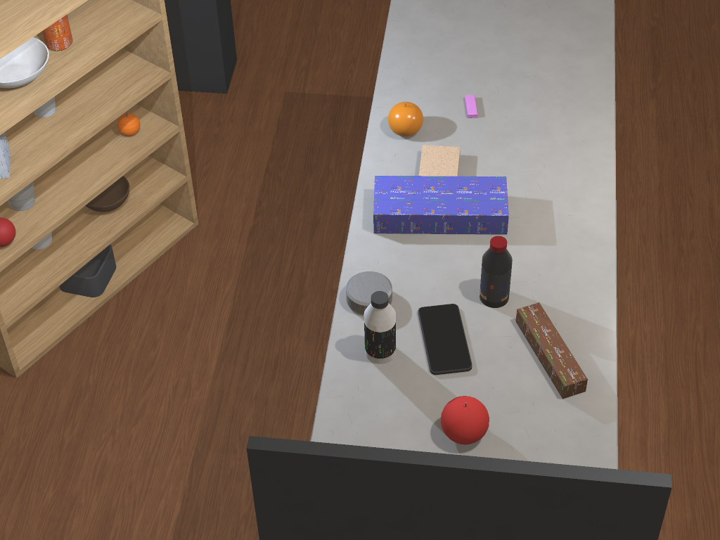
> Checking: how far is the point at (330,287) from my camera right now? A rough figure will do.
370cm
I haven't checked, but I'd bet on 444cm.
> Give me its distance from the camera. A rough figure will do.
370cm
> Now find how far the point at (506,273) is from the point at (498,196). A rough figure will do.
24cm
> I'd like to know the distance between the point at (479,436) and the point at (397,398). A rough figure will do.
18cm
